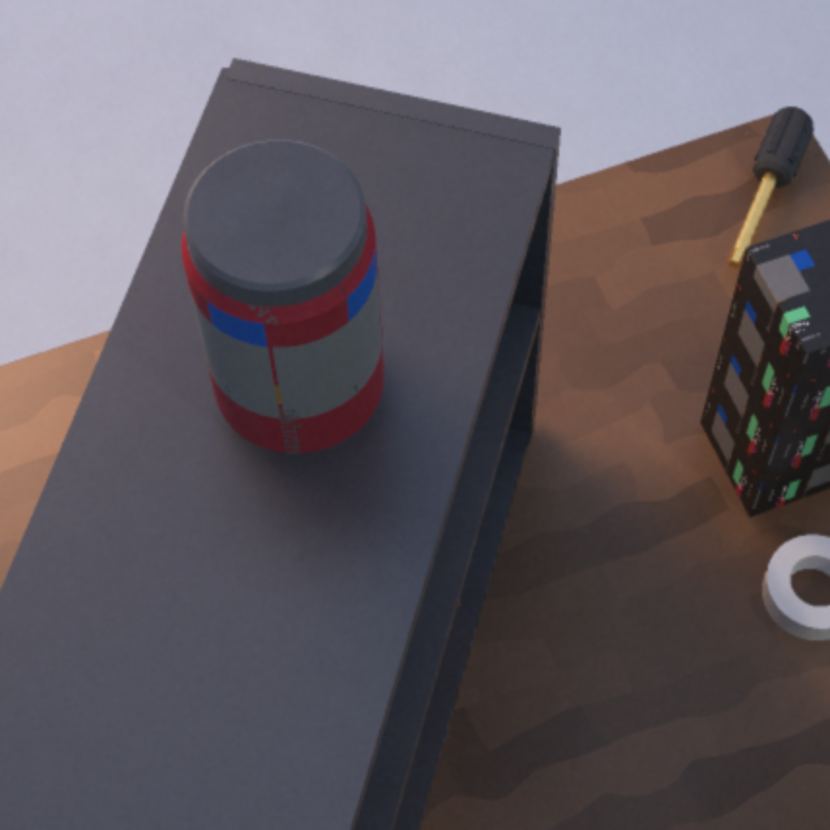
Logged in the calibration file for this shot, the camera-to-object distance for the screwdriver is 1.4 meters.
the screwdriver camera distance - 1.4 meters
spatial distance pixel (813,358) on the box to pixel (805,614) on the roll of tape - 0.22 meters
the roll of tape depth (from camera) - 1.22 meters
